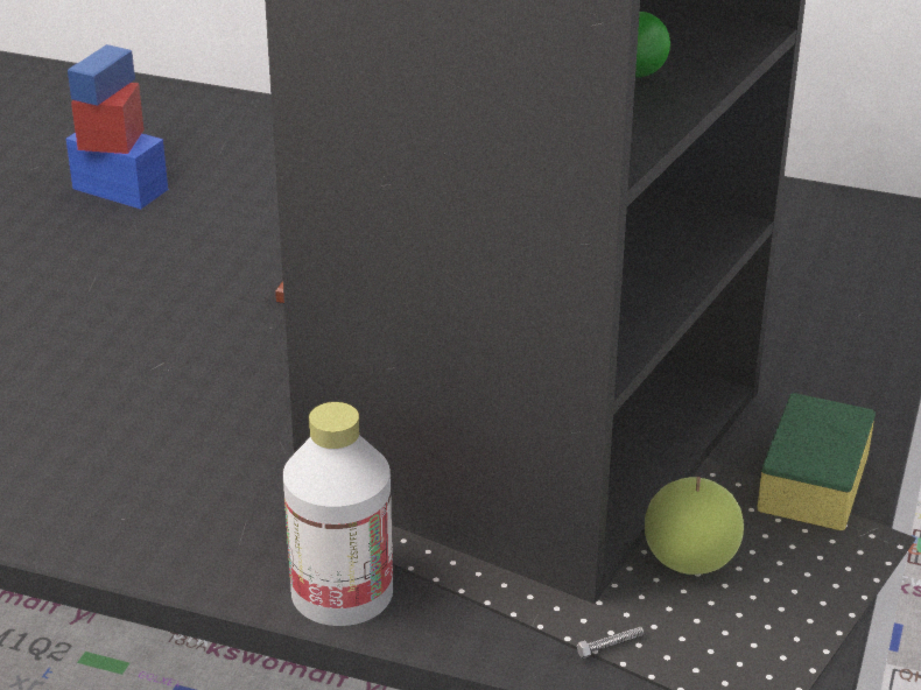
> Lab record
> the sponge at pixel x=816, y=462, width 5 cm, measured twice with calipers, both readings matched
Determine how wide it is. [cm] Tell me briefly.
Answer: Measured across, the sponge at pixel x=816, y=462 comes to 5 cm.
